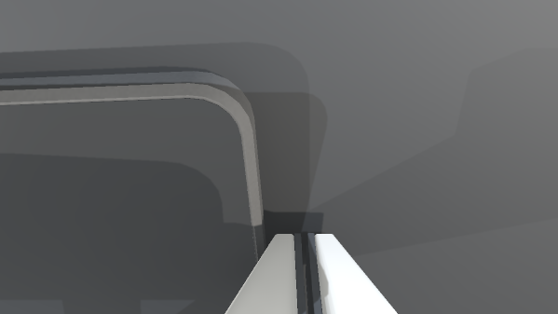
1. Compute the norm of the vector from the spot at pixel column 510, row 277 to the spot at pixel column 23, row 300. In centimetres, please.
12.4
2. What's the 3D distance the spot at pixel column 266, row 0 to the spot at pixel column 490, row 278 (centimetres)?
9.1
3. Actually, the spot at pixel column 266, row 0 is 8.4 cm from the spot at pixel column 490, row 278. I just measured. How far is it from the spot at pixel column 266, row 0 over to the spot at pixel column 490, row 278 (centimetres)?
8.4
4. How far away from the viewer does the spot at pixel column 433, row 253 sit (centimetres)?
9.4
